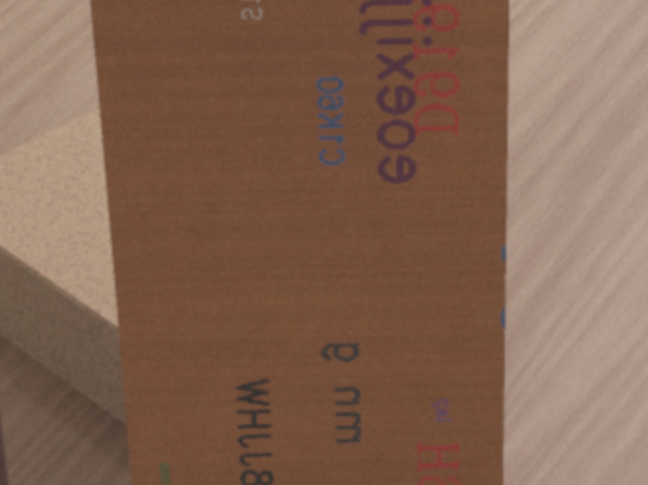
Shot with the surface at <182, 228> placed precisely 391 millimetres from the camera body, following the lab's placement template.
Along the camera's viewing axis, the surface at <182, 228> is 391 millimetres out.
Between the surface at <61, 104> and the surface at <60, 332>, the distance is 121 millimetres.
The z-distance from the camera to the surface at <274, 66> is 375 millimetres.
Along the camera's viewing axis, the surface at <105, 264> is 645 millimetres out.
